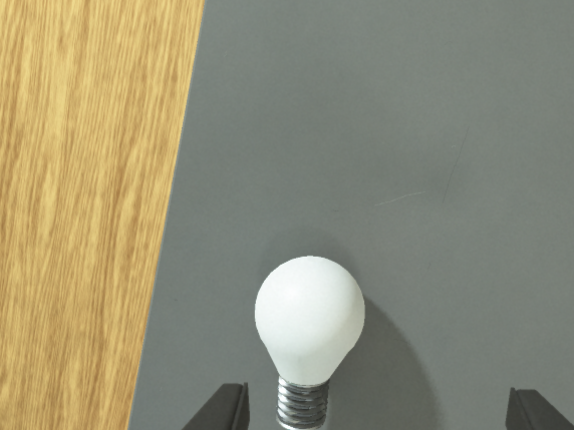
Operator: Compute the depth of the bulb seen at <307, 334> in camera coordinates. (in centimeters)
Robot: 23.5
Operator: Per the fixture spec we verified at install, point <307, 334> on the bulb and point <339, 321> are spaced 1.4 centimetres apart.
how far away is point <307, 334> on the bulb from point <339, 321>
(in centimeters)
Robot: 1.4
